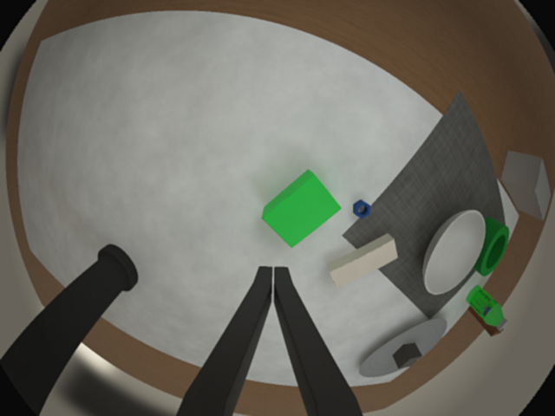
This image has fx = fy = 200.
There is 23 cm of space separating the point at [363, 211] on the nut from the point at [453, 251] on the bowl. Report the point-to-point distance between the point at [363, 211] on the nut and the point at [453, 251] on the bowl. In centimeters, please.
23 cm

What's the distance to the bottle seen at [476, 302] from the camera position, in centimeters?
around 26.9 cm

